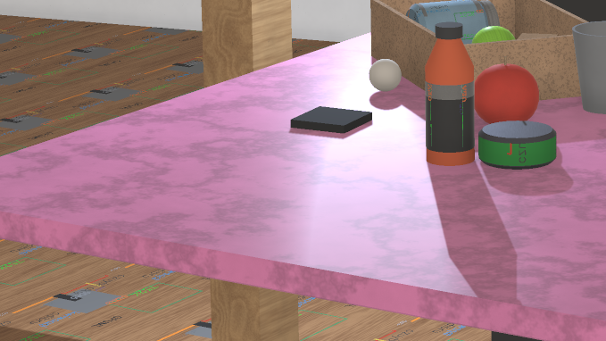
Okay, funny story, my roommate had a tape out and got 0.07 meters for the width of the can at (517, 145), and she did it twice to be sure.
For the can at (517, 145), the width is 0.07 meters.
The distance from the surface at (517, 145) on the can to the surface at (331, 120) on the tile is 0.24 meters.
